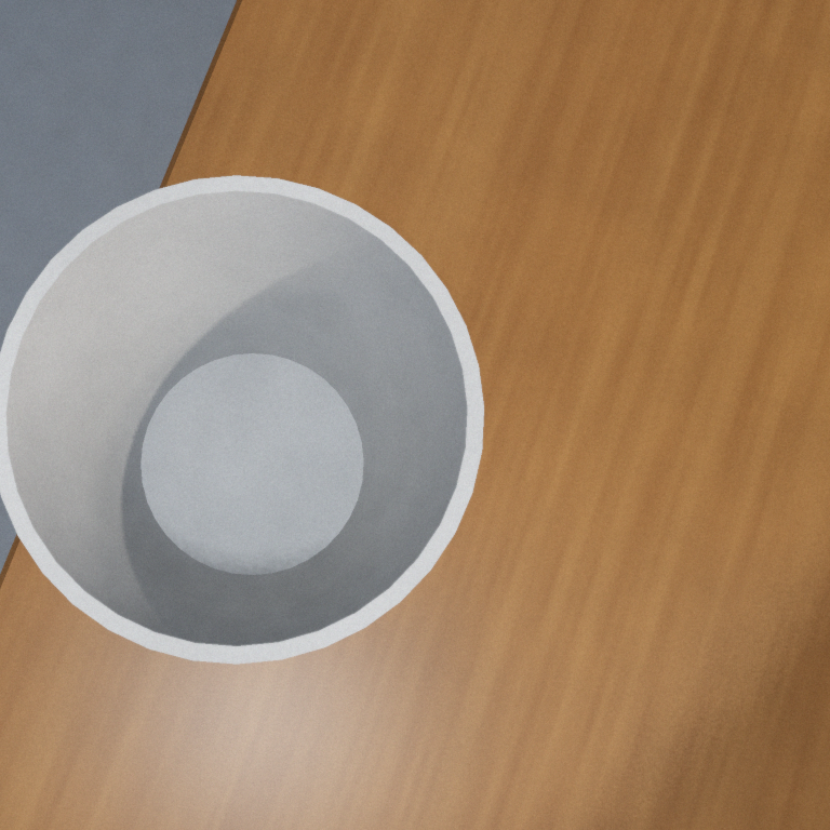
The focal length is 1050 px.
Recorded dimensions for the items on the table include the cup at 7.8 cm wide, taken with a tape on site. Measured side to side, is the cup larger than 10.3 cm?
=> No
